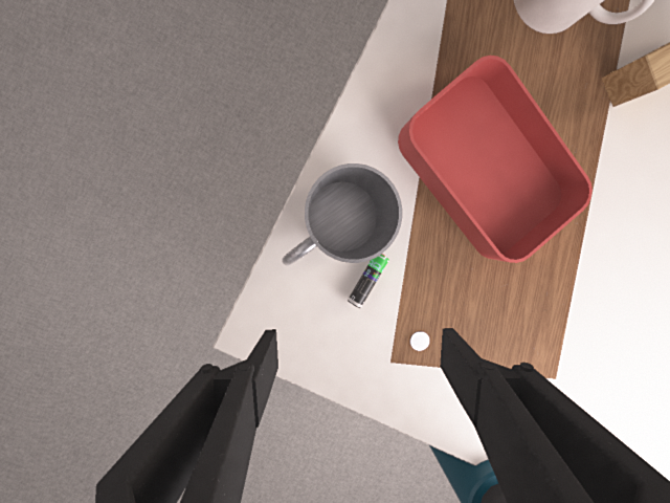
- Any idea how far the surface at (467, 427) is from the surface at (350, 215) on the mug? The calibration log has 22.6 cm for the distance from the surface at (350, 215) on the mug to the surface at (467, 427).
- 22.6 cm
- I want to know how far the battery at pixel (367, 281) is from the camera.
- 25.5 cm
